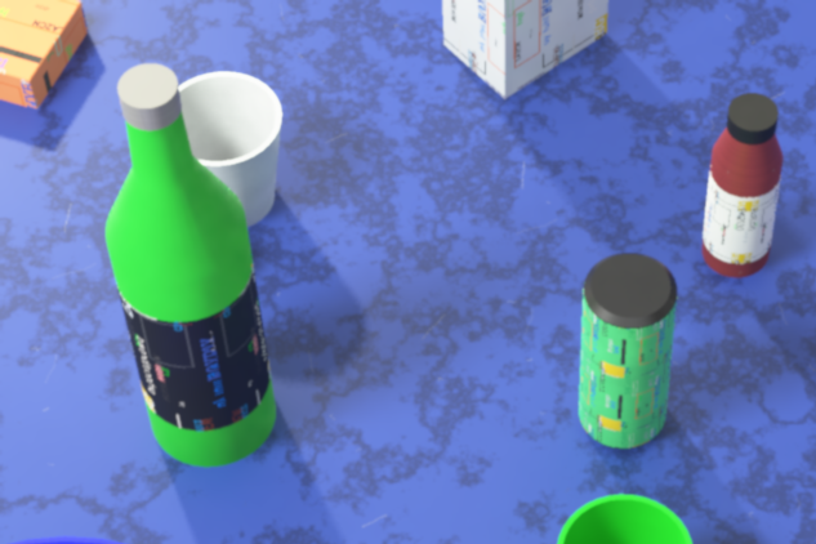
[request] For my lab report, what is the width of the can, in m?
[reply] approximately 0.05 metres
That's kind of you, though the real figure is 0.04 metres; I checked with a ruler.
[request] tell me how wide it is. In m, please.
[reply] 0.04 metres
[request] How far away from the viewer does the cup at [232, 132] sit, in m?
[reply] approximately 1.15 metres
